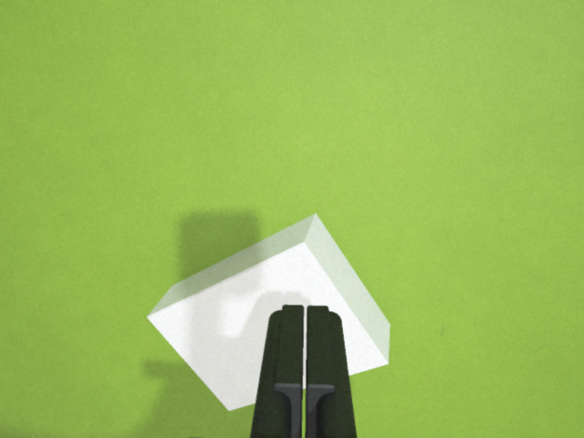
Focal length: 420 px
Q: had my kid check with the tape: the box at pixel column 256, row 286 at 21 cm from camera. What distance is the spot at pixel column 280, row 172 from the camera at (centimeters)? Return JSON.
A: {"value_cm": 21.4}
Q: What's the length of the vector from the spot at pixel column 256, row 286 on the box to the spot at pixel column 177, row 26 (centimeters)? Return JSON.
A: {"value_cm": 12.8}
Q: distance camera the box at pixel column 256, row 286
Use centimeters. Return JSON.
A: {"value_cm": 21}
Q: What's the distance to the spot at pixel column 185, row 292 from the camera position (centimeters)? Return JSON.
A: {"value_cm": 23.5}
